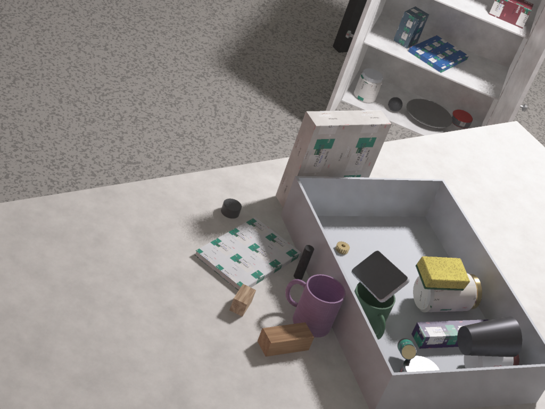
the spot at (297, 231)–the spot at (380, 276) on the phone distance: 0.28m
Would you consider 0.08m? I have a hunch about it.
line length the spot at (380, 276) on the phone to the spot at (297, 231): 0.28m
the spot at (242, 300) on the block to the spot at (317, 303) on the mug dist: 0.16m
